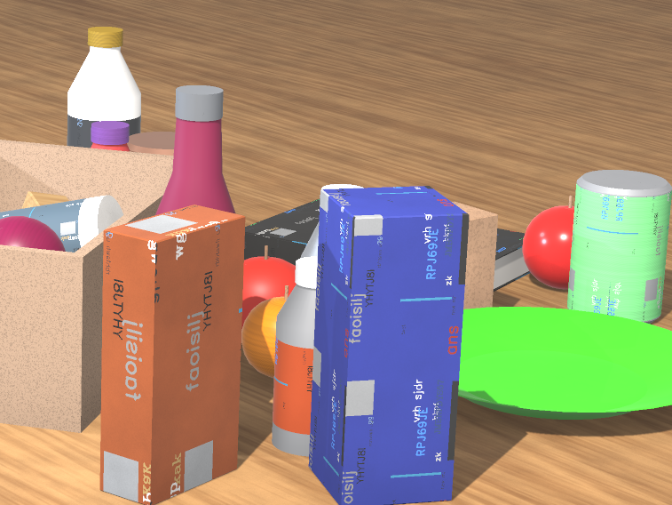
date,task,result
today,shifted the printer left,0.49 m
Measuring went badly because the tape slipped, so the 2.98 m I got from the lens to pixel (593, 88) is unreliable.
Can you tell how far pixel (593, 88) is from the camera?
2.69 m
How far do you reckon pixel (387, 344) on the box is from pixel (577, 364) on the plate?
0.34 m
